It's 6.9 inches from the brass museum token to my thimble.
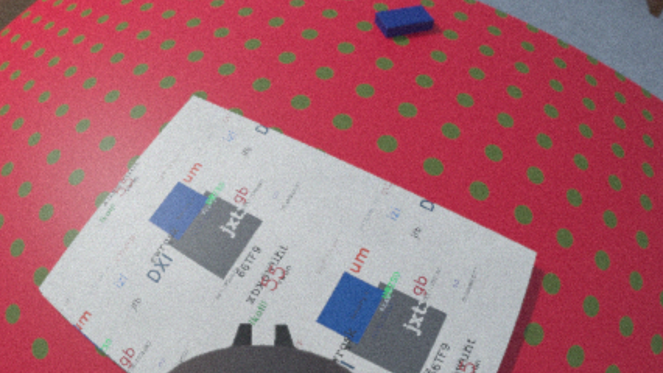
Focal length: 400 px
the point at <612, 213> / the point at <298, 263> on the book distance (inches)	8.9
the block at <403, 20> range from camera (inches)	12.1
